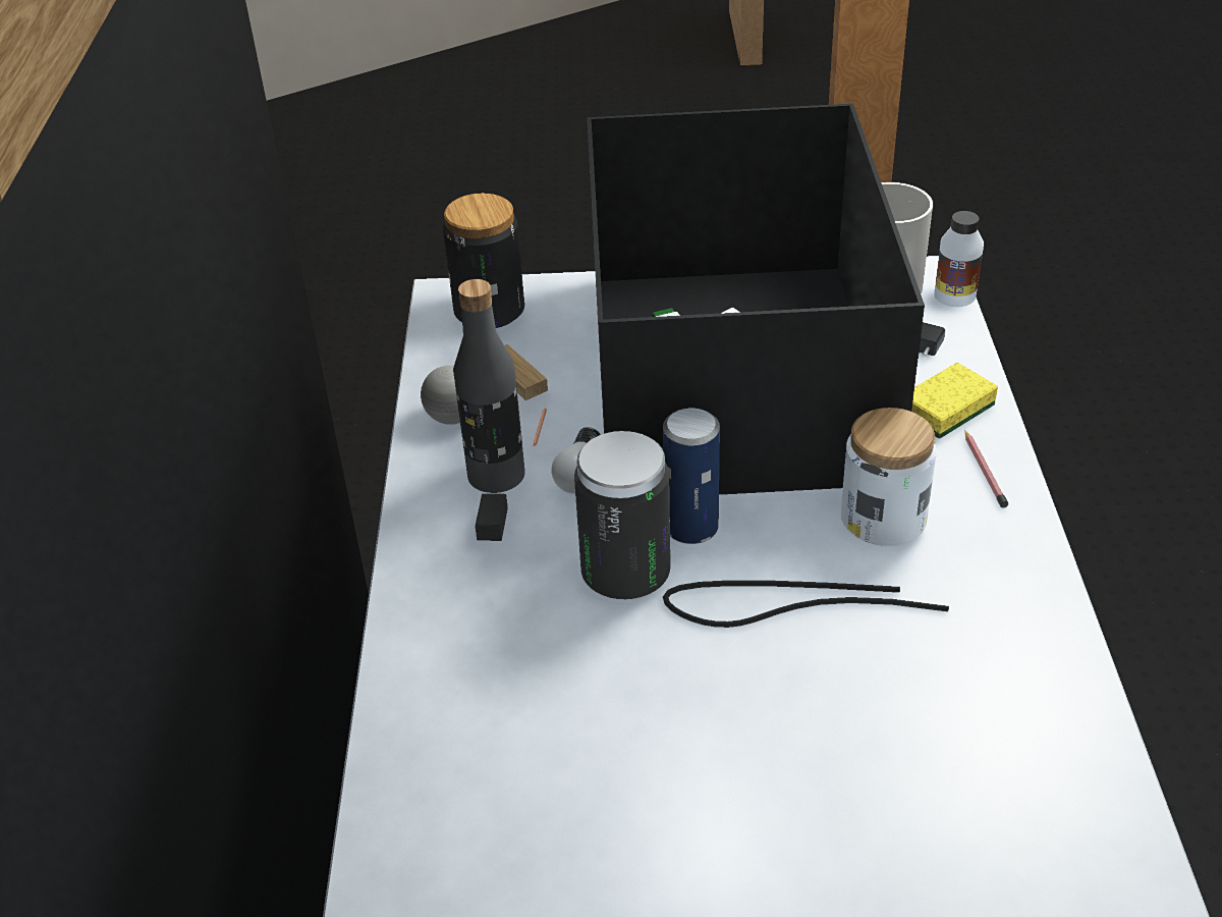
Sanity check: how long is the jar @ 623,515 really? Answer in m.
around 0.16 metres
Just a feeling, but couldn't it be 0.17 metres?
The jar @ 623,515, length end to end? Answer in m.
around 0.16 metres
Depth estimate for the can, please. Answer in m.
around 1.37 metres
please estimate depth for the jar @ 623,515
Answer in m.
around 1.3 metres
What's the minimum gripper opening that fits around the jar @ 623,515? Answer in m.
around 0.08 metres
